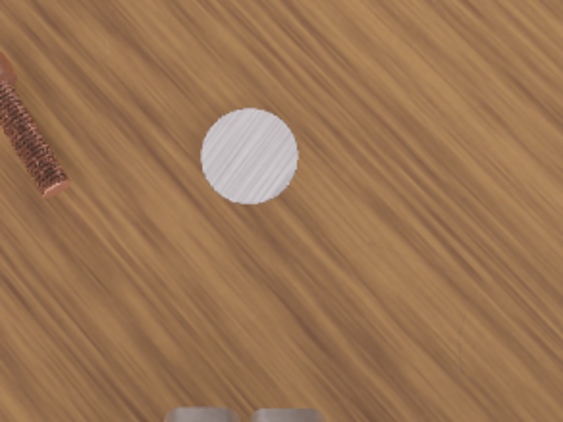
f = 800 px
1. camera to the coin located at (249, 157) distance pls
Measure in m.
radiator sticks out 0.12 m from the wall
0.194
